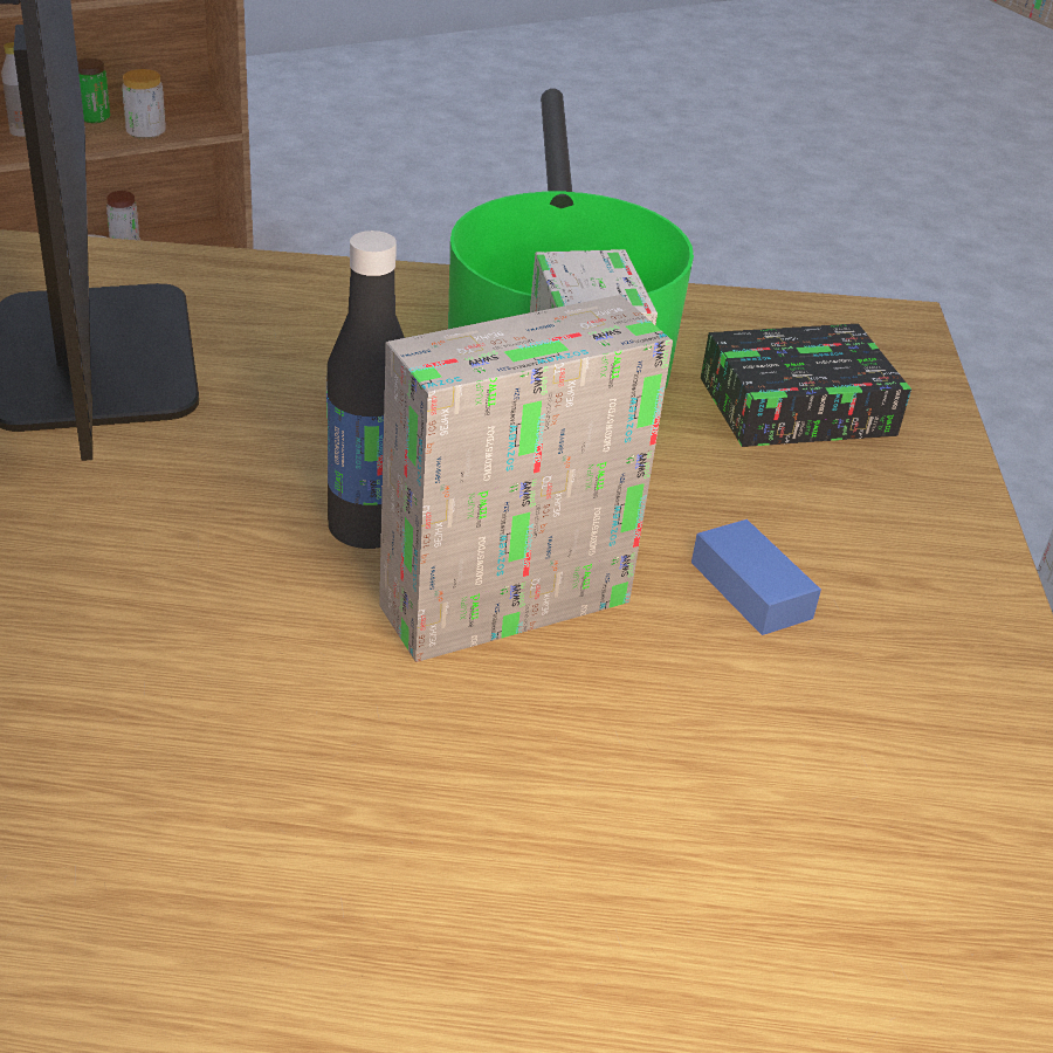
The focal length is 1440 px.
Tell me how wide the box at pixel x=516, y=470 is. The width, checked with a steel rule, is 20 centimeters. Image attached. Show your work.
True size ≈ 20.0 cm (given)
So the width is 20.0 cm.
